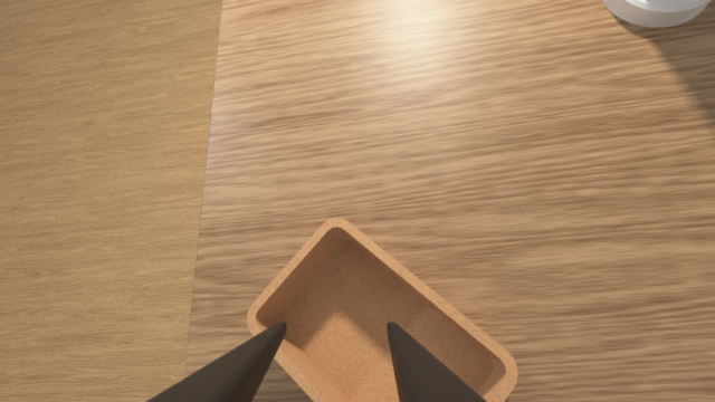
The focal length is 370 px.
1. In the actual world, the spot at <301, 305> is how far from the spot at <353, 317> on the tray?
around 4.4cm
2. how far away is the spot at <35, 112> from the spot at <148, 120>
around 53.9cm
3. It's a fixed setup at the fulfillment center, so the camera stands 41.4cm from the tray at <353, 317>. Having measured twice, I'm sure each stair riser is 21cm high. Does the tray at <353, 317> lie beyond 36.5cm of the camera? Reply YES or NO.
YES
